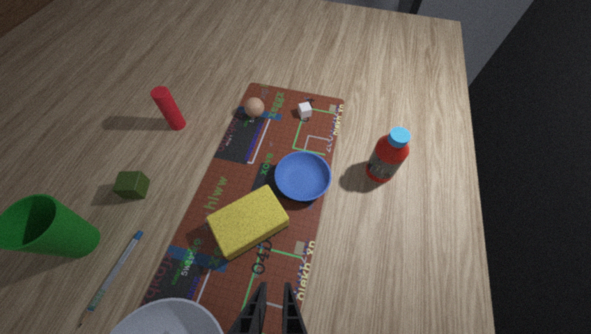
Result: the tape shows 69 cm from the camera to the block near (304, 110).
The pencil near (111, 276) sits 49 cm from the camera.
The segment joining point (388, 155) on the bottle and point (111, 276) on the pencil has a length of 59 cm.
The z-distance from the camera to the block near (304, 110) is 69 cm.
